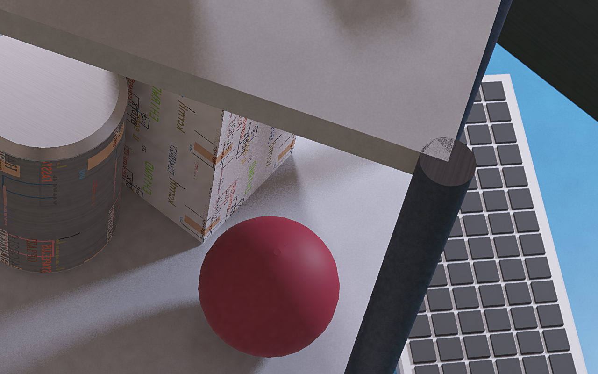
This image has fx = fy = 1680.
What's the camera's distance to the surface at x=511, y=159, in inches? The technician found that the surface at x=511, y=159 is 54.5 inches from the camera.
Using the given value, 54.5 inches.
